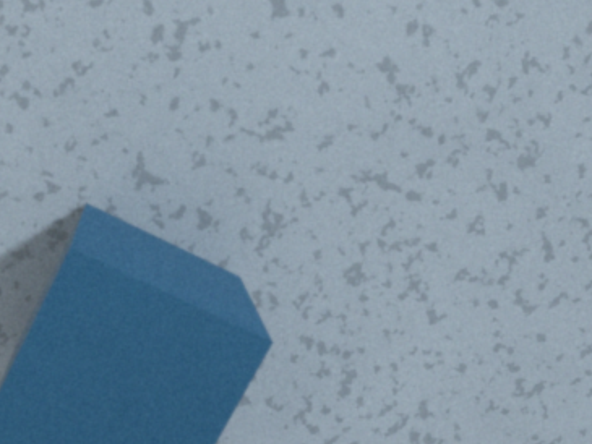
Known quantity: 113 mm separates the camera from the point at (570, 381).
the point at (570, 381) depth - 113 mm
